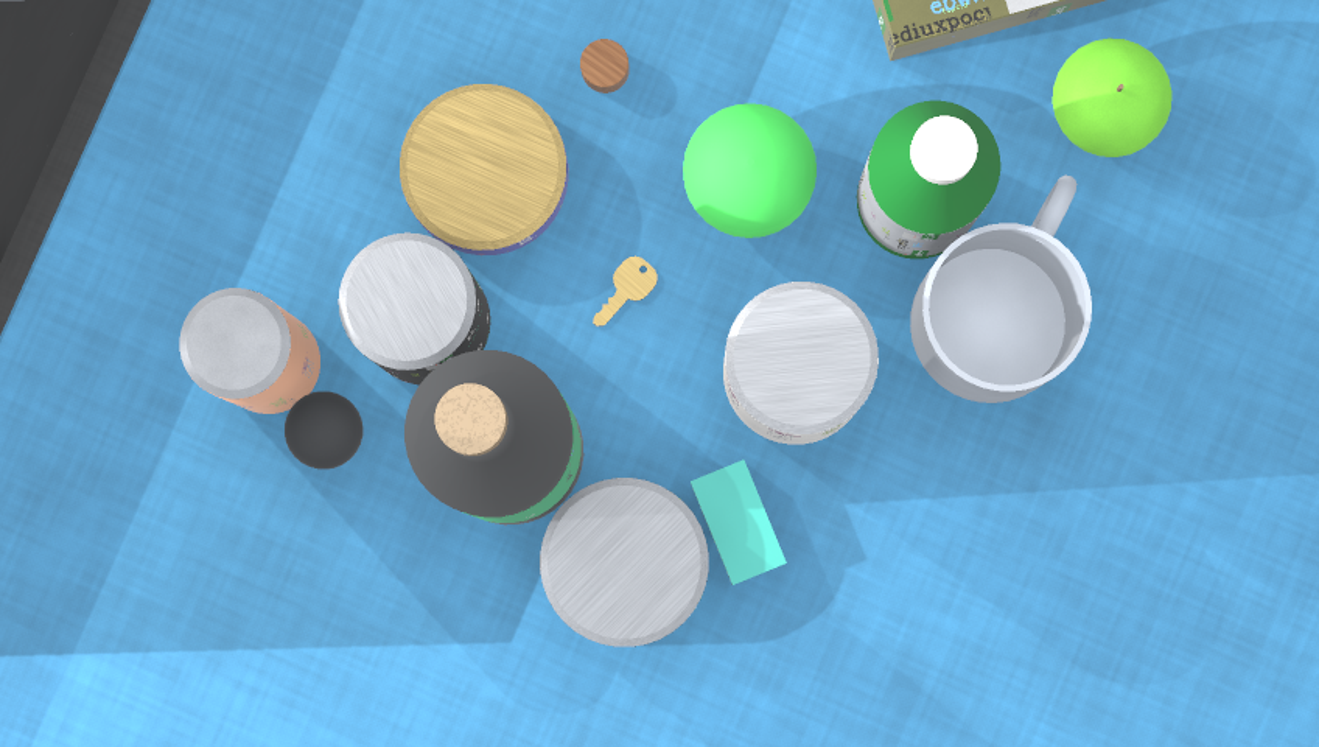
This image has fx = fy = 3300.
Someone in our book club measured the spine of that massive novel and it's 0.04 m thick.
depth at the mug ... 1.69 m
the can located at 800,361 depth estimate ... 1.59 m
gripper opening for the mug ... 0.1 m
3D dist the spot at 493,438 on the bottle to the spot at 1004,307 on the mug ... 0.39 m
